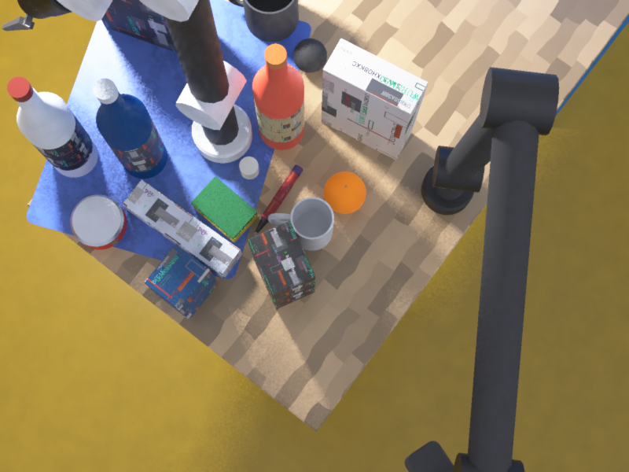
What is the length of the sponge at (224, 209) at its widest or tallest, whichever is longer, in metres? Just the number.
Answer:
0.1
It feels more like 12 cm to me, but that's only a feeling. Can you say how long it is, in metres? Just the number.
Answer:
0.1
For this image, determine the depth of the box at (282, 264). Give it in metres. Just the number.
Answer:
1.31
